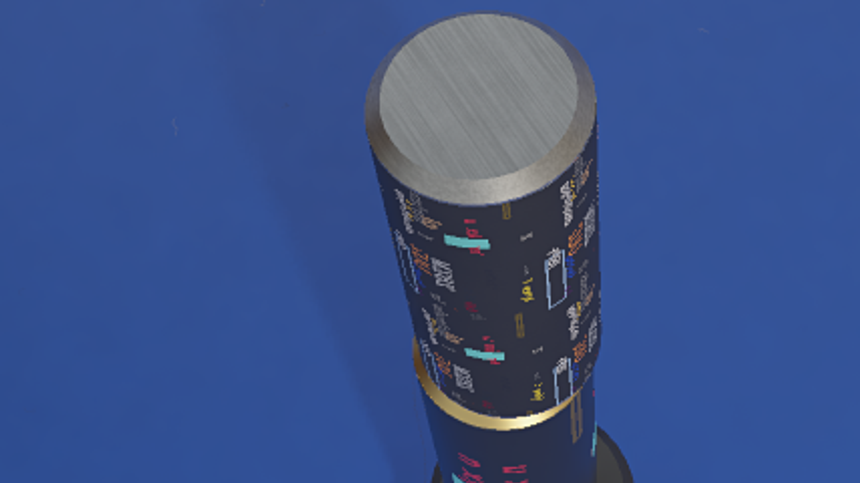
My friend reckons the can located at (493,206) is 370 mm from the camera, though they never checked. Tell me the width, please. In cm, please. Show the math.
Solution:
Distance from the camera ~ 40.7 cm
Edges: (388, 218), (597, 210)
Size in the image = sqrt((597 - 388)**2 + (218 - 210)**2) = 209 px
Focal length ~ 1690 px
Real size = distance from the camera * size in the image / focal length = 40.7 * 209 / 1690 = 5.0 cm
